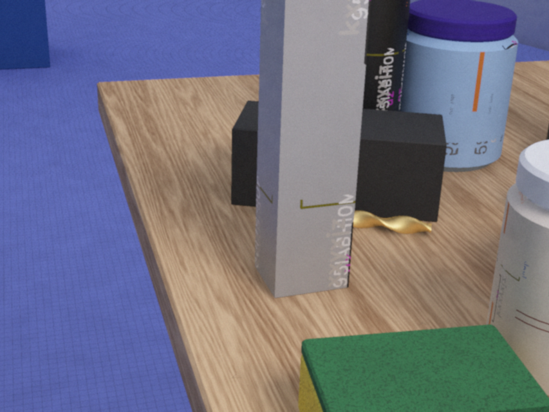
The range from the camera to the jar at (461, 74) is 58 cm.
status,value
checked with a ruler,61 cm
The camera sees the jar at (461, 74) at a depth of 61 cm.
